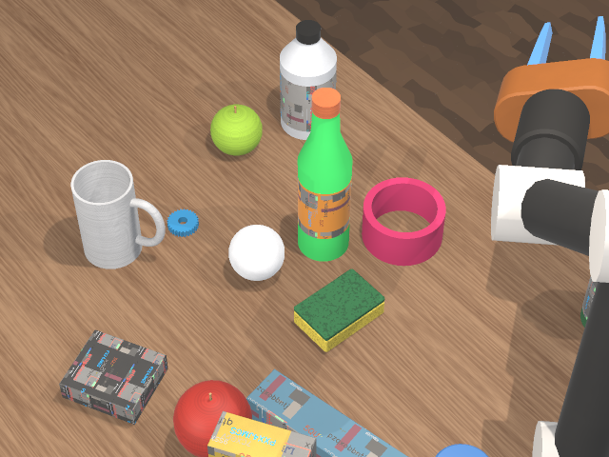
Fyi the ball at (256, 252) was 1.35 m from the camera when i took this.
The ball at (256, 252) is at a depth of 1.35 m.
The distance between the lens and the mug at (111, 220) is 1.35 m.
